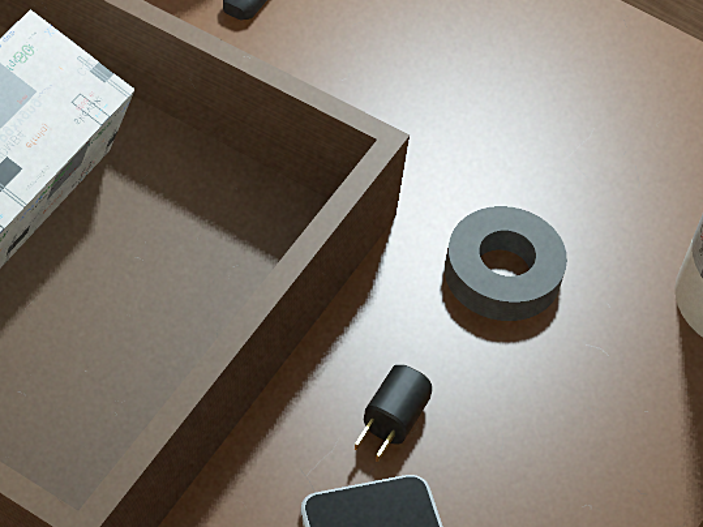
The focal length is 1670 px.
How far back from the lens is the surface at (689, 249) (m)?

0.947 m.

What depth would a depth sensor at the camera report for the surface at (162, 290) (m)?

0.938 m.

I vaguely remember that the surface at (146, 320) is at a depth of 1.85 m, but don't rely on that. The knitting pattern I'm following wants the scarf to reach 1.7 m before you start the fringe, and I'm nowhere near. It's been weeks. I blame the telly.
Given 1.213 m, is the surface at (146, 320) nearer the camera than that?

Yep.

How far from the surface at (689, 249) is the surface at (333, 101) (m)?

0.214 m.

